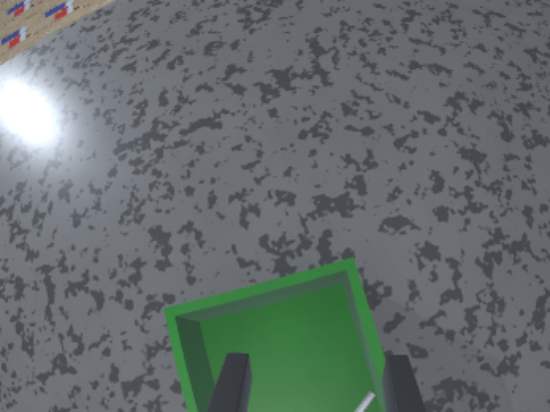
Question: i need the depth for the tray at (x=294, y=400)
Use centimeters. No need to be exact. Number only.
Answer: 18

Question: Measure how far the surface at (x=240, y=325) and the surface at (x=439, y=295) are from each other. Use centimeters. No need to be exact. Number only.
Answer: 11

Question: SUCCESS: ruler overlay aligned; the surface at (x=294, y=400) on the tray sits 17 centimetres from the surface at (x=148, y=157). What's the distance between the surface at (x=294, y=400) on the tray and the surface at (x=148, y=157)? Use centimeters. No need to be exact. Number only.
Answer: 17

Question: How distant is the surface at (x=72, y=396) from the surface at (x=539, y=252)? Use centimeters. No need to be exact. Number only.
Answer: 29

